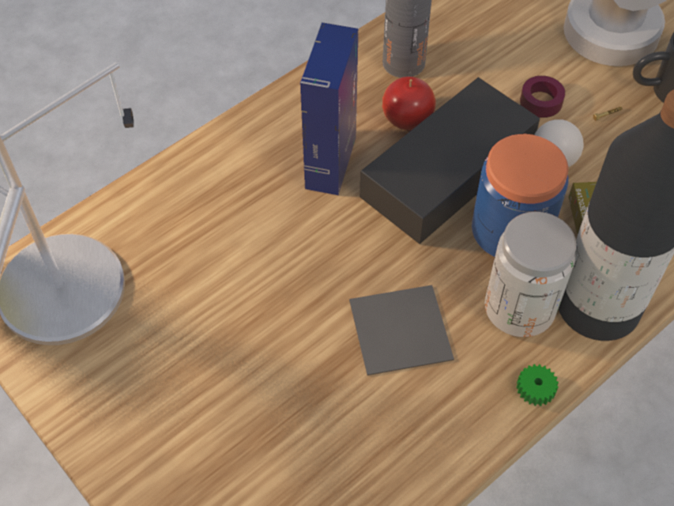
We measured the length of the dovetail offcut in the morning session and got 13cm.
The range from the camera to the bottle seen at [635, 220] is 85.1cm.
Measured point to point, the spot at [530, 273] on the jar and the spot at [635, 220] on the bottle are 11.6cm apart.
